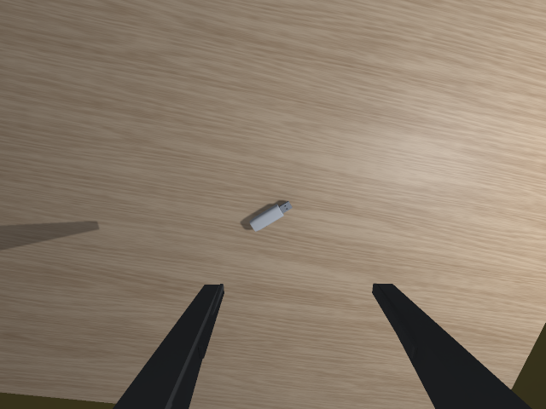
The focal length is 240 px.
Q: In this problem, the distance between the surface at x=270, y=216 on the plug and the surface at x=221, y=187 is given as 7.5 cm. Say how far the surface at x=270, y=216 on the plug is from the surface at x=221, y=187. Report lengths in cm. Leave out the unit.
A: 7.5
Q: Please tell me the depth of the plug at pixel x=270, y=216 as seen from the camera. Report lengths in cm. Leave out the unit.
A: 31.9
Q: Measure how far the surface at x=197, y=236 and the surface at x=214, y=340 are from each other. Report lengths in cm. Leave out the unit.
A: 17.3
